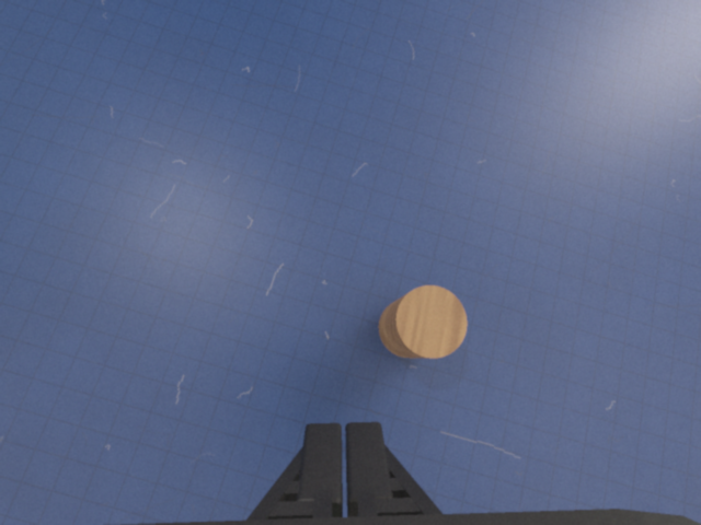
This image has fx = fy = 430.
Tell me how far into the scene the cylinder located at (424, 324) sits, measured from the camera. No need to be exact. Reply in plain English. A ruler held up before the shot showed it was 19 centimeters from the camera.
19 centimeters, going by the figure you gave.
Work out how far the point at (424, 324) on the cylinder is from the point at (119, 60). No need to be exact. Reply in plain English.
I get 23 centimeters.
